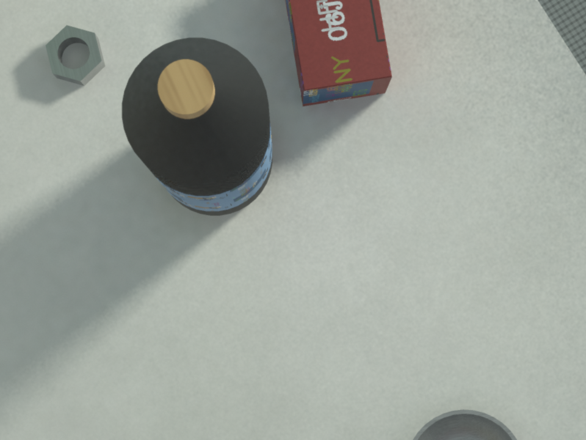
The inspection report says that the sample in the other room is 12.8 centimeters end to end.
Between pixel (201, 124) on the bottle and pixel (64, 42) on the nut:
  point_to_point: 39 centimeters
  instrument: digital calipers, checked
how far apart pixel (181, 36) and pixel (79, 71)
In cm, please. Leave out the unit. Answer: 10.6
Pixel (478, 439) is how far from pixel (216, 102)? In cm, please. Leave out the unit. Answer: 49.6
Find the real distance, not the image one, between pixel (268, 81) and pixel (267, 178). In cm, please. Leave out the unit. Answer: 10.3
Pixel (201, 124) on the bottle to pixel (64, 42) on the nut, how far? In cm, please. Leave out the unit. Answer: 39
